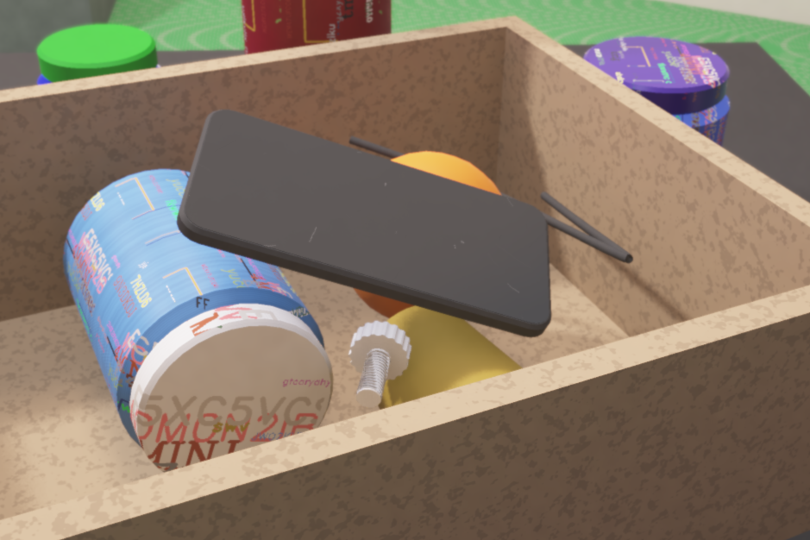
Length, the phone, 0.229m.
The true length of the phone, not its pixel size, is 0.229m.
